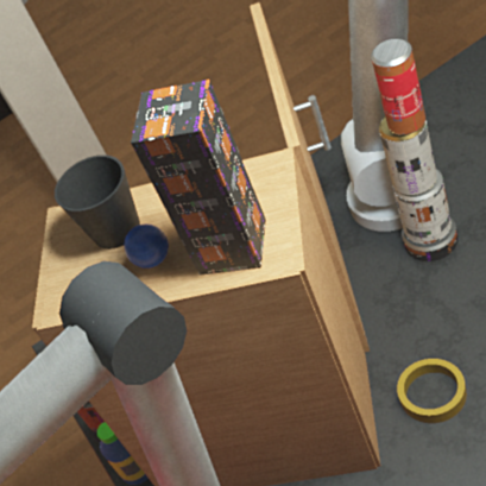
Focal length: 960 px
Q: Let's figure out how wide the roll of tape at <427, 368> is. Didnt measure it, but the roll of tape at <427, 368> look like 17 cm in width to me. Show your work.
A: Distance ≈ 137.5 cm
Endpoints: (399, 399), (464, 383)
Size in pixels = √((464 - 399)² + (399 - 383)²) = 67 px
Actual size = distance · size in pixels / focal length = 137.5 · 67 / 960 = 9.6 cm
